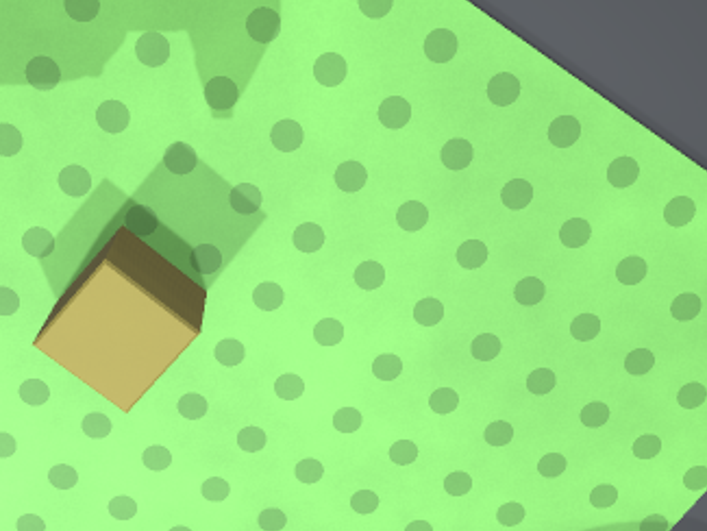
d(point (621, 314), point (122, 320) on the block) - 147 mm
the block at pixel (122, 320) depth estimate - 228 mm
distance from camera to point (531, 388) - 281 mm
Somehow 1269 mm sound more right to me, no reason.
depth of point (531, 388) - 281 mm
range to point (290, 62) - 241 mm
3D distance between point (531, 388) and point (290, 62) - 123 mm
